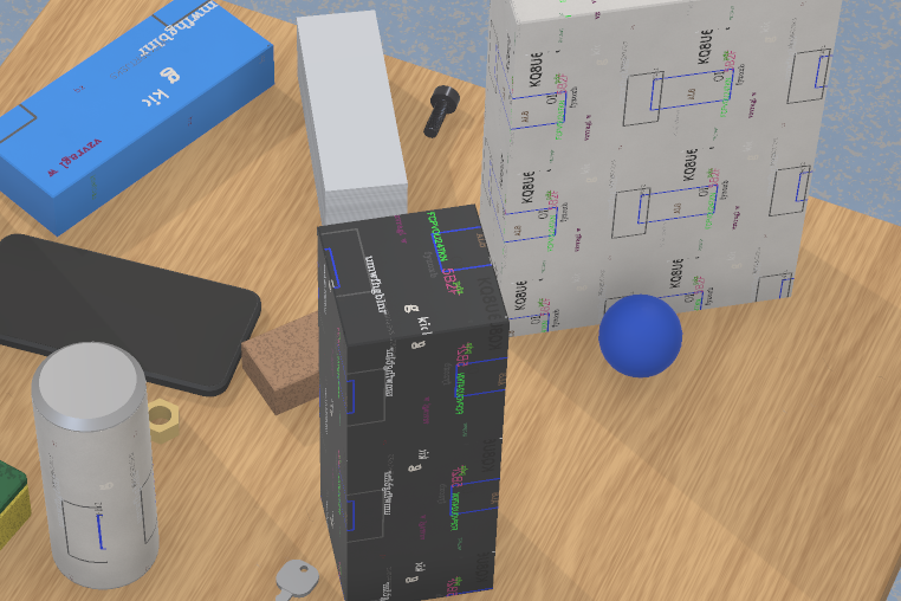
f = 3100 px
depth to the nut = 1.58 m
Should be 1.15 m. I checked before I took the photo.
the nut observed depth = 1.15 m
